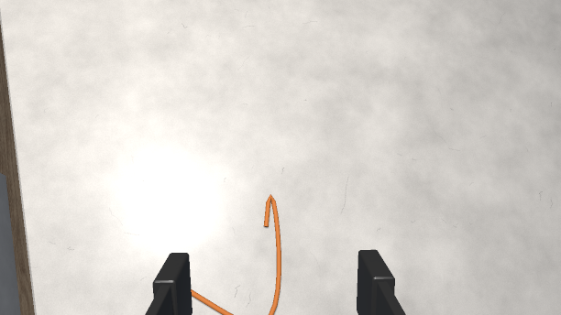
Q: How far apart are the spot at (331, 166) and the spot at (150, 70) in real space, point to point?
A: 0.192 m.
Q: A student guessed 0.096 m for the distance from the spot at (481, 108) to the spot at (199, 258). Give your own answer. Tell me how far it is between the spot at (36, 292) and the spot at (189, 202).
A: 0.13 m.
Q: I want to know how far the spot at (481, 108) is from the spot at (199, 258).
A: 0.324 m.
